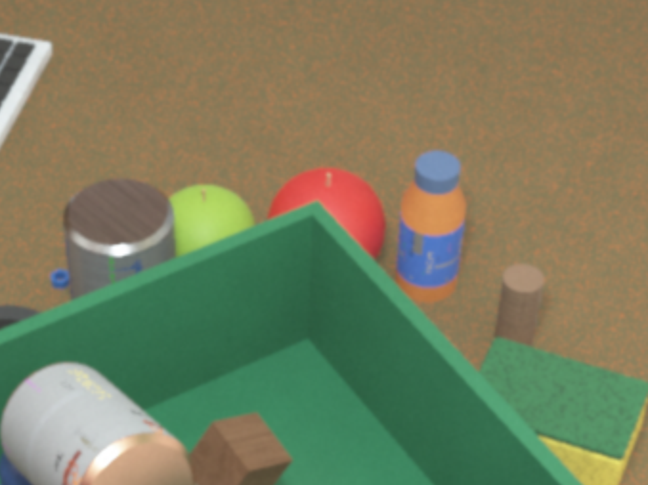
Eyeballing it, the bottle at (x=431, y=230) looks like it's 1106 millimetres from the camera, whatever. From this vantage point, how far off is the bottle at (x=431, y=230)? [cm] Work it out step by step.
True span ≈ 4.2 cm
Endpoints: (399, 223), (460, 229)
Span in the image = √((460 − 399)² + (229 − 223)²) = 61 px
Focal length ≈ 1820 px
Distance from the camera = focal length × true span ÷ span in the image = 1820 × 4.2 ÷ 61 = 125.3 cm
